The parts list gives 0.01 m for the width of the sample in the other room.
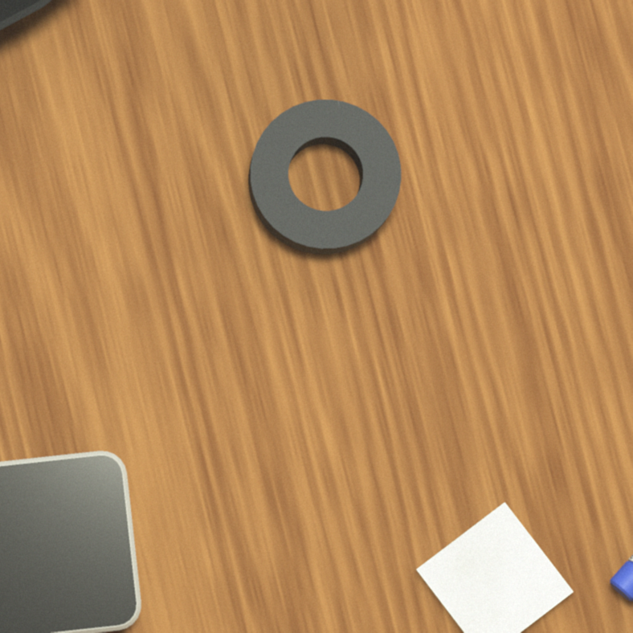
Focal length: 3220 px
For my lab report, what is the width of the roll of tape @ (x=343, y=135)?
About 0.06 m
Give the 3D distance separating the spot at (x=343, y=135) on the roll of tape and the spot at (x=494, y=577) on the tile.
About 0.2 m
